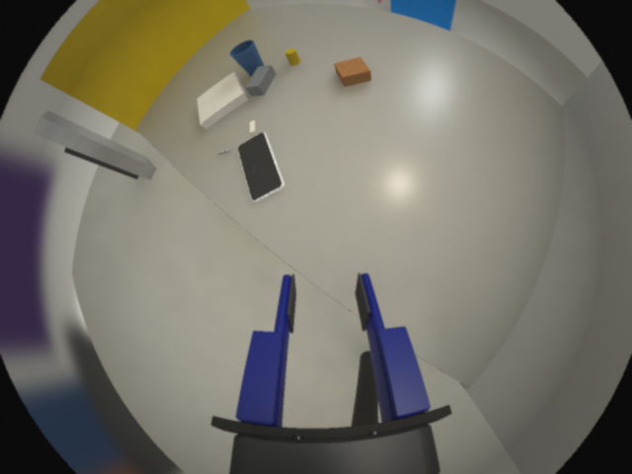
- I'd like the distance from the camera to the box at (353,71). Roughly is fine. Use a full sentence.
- In camera coordinates, the box at (353,71) has a depth of 35 centimetres.
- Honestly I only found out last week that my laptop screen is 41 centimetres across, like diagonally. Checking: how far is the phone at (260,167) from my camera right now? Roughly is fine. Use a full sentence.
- The phone at (260,167) sits 40 centimetres from the camera.
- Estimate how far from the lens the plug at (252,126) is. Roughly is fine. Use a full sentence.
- The plug at (252,126) sits 43 centimetres from the camera.
